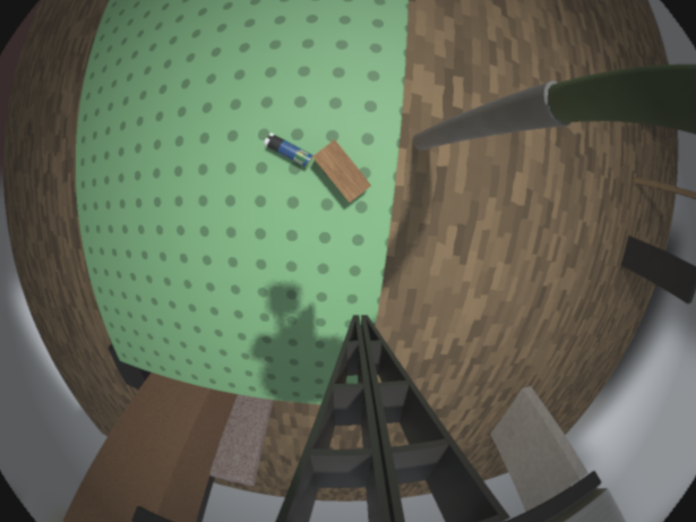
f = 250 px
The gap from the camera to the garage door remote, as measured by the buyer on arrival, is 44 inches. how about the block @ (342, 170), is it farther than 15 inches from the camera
no
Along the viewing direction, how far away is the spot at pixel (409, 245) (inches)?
52 inches
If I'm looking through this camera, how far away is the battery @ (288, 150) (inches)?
12 inches
